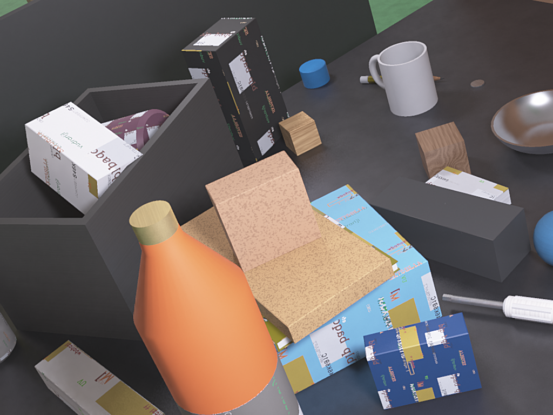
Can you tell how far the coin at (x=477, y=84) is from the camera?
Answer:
123.2 cm
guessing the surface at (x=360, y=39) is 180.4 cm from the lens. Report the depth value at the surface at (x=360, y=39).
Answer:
183.6 cm
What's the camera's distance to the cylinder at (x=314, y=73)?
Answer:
136.4 cm
